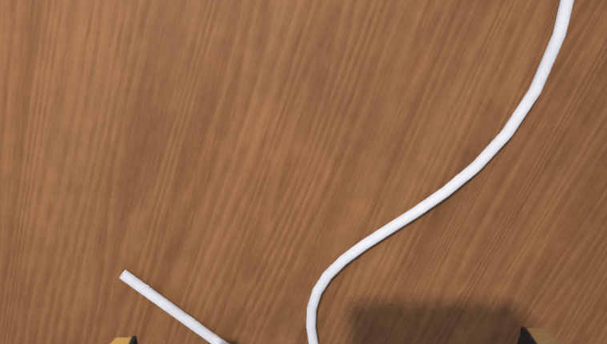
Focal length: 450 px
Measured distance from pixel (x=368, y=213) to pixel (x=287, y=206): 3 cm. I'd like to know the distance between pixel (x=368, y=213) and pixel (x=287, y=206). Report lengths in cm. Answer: 3
